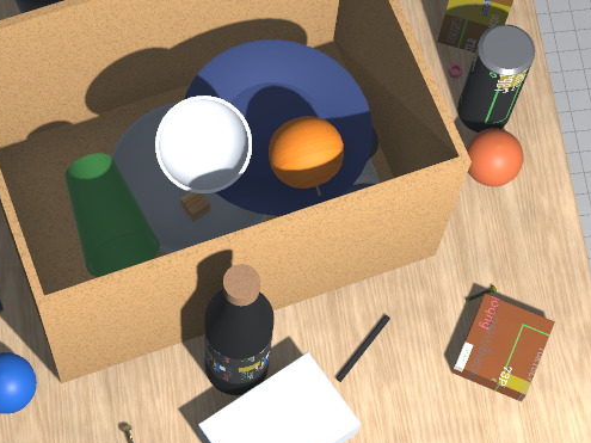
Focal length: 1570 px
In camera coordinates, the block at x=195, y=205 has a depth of 1.5 m.
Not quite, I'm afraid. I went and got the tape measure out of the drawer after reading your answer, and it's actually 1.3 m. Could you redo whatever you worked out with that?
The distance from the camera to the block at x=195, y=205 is 1.3 m.
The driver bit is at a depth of 1.28 m.
